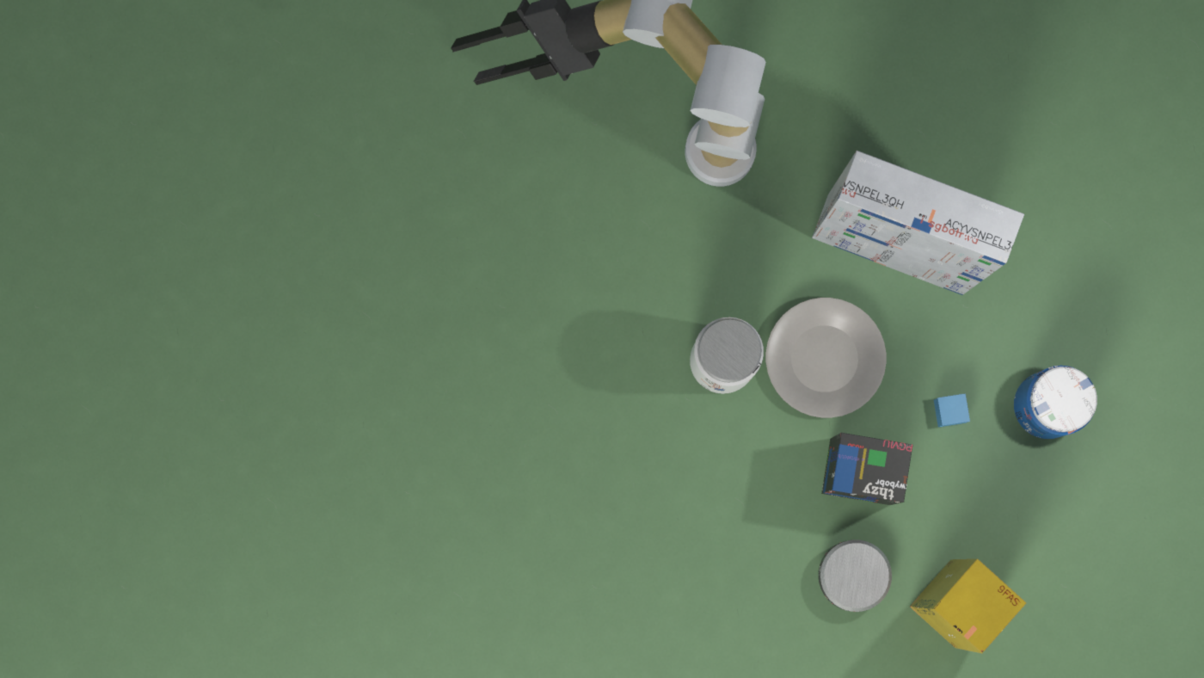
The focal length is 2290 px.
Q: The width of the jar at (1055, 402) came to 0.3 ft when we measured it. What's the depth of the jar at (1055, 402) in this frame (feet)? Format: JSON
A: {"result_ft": 7.7}
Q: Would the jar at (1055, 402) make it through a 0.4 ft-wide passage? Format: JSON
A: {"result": true}
